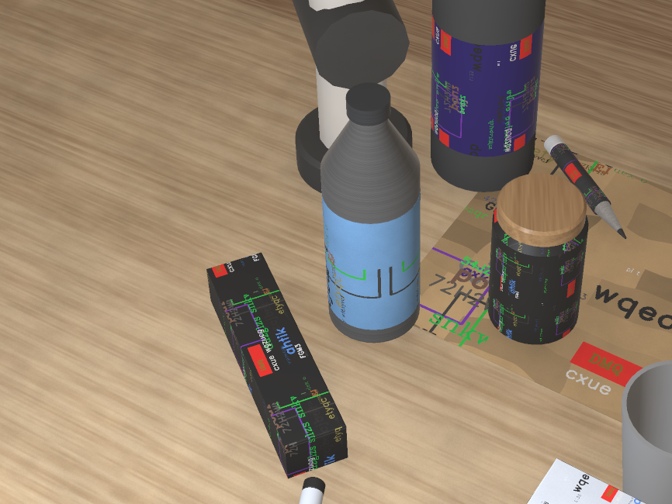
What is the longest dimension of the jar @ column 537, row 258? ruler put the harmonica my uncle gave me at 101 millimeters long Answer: 130 millimeters
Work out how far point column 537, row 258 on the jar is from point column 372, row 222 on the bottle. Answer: 118 millimeters
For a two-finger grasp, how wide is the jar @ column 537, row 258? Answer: 66 millimeters
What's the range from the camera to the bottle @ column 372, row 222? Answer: 962 millimeters
